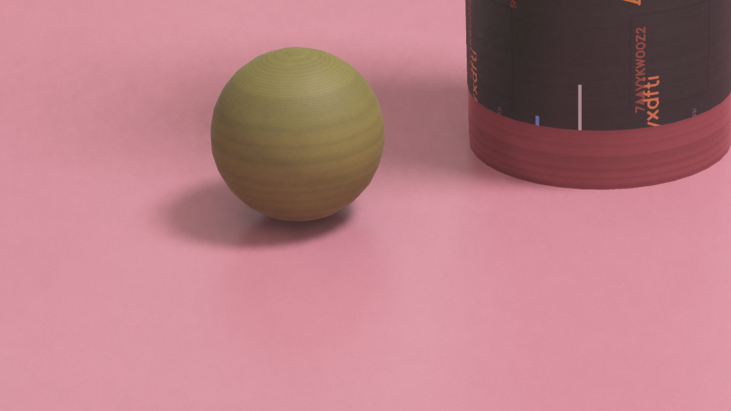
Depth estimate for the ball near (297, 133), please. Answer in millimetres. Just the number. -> 521
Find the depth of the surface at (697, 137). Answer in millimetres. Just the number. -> 557
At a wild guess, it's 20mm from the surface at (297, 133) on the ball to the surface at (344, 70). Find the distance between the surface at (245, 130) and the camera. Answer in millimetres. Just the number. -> 524
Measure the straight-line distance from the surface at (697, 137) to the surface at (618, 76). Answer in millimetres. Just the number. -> 28
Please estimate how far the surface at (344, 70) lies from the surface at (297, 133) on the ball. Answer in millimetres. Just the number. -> 21
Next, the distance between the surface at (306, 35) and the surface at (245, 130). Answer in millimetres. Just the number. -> 140
